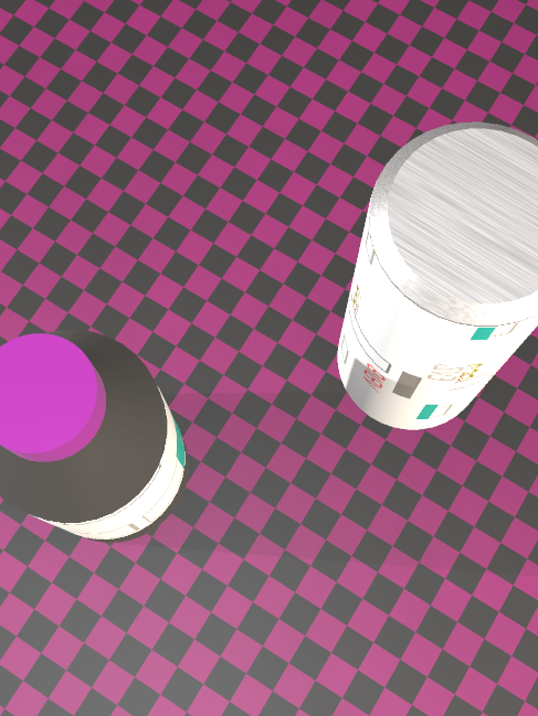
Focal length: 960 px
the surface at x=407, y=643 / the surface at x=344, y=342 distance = 10.5 centimeters
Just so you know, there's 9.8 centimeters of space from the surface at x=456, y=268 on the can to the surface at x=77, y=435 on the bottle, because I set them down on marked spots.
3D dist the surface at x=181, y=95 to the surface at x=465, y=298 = 20.5 centimeters
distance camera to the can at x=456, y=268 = 22.2 centimeters
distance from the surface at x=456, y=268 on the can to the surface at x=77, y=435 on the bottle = 9.8 centimeters
